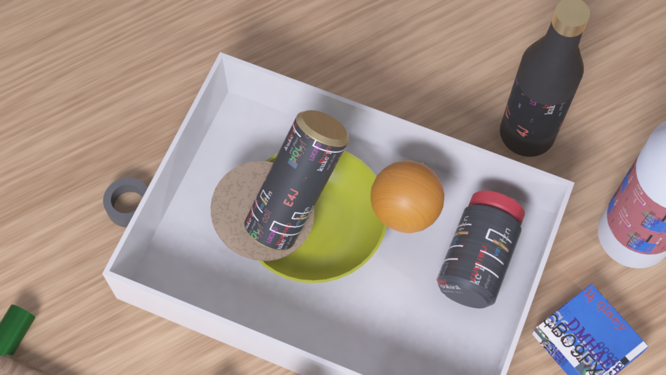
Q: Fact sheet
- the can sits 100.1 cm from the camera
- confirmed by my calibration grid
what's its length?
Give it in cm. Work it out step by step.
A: Depth ≈ 100.1 cm, as given
Edges: (263, 247), (329, 115)
Size in the image = √((329 - 263)² + (247 - 115)²) = 148 px
Focal length ≈ 1070 px
Actual size = depth · size in the image / focal length = 100.1 · 148 / 1070 = 13.8 cm
